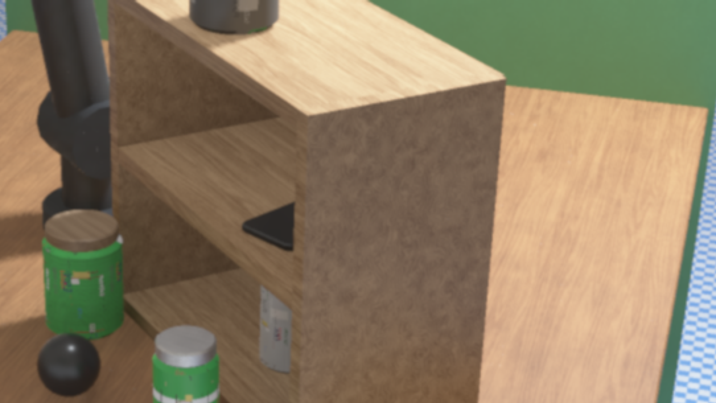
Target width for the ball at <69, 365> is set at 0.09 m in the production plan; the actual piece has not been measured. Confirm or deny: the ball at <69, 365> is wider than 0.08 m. No.
